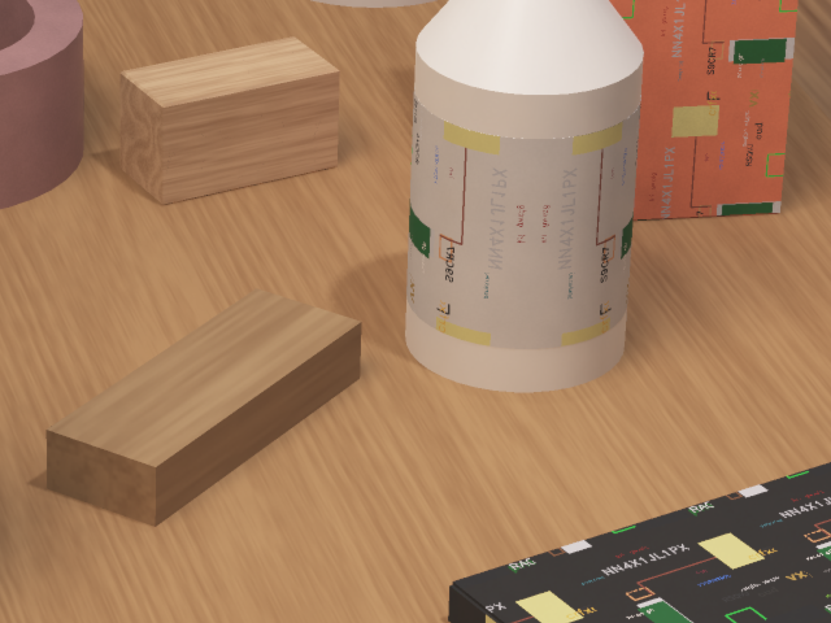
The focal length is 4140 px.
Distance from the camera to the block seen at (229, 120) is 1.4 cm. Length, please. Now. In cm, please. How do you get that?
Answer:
1.4 cm can't be right, so I'll go by the picture.
Distance from the camera: about 138.0 cm
Opposite edges: (121, 142), (338, 98)
Size in the image = sqrt((338 - 121)^2 + (142 - 98)^2) = 221 px
Real size = distance from the camera * size in the image / focal length = 138.0 * 221 / 4140 = 7.4 cm
